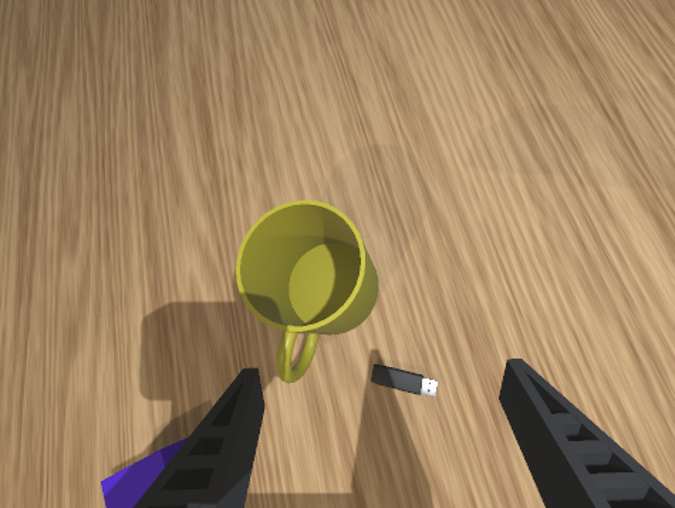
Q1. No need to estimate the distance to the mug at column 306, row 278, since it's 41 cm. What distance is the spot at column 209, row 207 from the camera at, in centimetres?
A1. 46.2 cm.

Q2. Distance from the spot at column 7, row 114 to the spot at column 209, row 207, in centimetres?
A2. 39.8 cm.

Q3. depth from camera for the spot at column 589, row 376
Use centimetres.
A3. 33.8 cm.

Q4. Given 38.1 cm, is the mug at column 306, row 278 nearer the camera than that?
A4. No.

